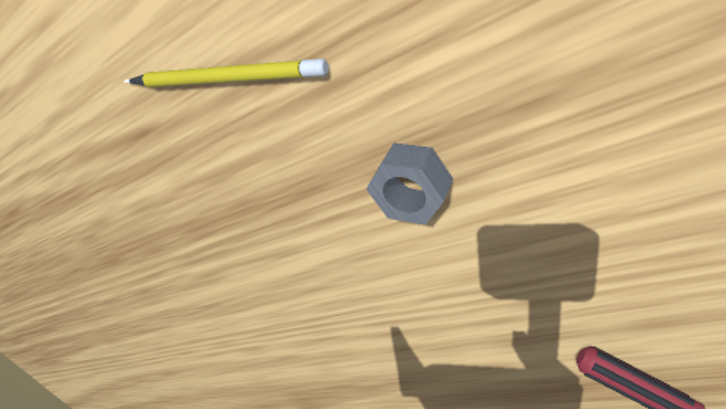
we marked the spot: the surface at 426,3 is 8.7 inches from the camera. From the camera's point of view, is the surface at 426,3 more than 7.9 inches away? yep
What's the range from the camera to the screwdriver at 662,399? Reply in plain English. Depth: 11.7 inches.
